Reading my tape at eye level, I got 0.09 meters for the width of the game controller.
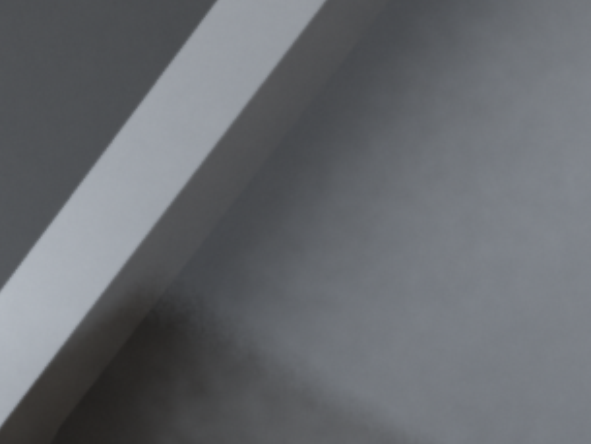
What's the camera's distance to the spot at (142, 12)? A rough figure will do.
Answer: 0.11 meters.
